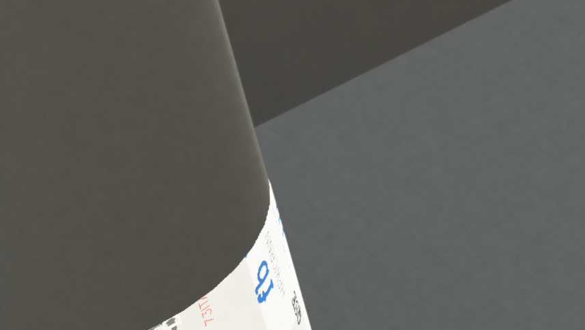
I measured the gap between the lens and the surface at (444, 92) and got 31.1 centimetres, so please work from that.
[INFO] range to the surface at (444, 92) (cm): 31.1
